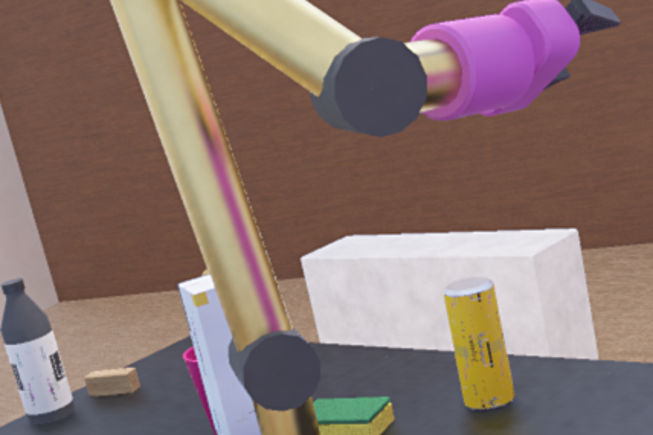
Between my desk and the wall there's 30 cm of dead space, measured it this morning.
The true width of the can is 5 cm.
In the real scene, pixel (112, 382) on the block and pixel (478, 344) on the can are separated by 58 cm, point to point.
